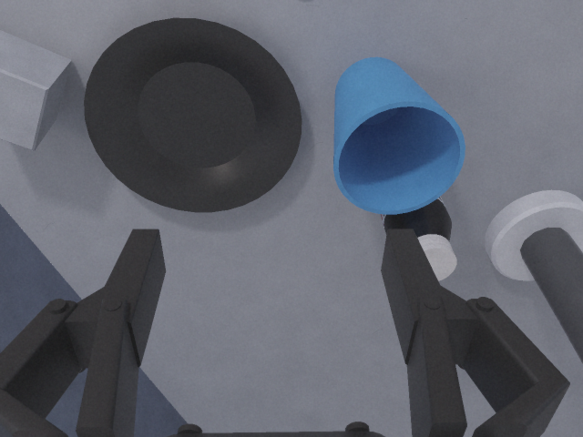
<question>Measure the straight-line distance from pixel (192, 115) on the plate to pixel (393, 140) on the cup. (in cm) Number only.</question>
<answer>14.4</answer>
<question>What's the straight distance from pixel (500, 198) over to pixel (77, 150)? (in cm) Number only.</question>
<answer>34.2</answer>
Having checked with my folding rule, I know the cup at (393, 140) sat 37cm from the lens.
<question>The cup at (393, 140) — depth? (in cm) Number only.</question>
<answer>37</answer>
